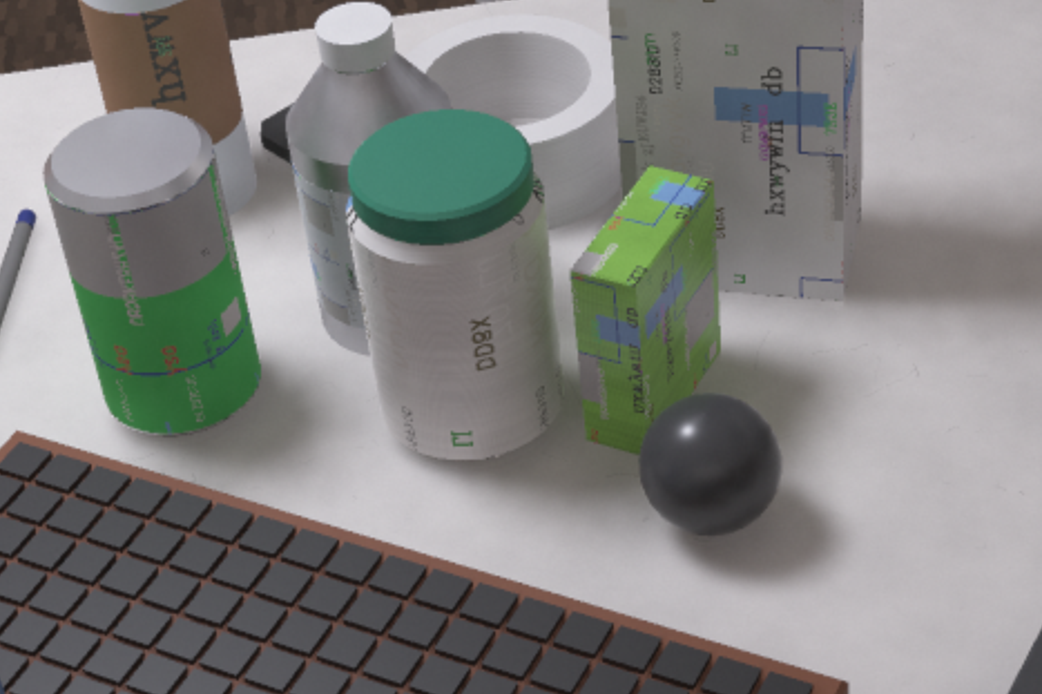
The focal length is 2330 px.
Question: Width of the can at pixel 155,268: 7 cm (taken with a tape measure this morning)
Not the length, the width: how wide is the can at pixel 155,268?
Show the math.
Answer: Actual span = 7.0 cm (as stated)
Answer: 7.0 cm
